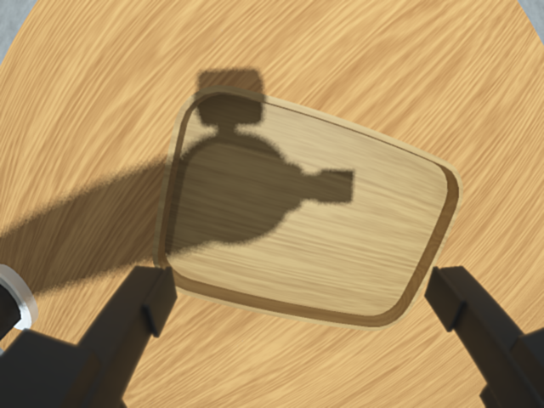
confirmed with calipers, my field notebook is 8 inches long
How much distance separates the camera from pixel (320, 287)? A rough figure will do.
9 inches

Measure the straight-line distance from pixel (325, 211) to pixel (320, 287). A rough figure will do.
3 inches

